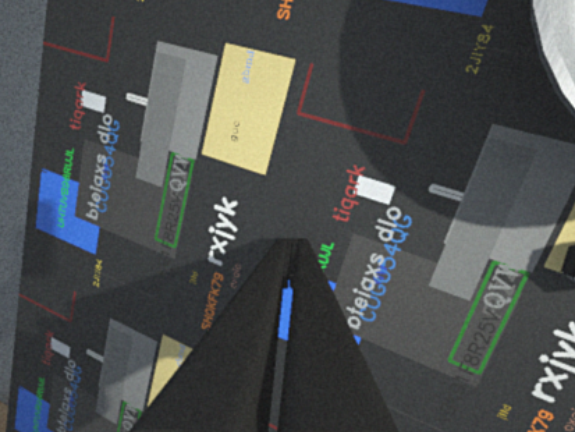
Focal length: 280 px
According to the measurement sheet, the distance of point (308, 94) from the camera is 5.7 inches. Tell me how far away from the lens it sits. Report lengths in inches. From what you told me, 5.7 inches.
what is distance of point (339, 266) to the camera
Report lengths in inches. Depth: 5.9 inches.
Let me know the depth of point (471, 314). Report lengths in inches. The camera is 5.1 inches from point (471, 314).
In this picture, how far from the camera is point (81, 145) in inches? 7.8 inches from the camera.
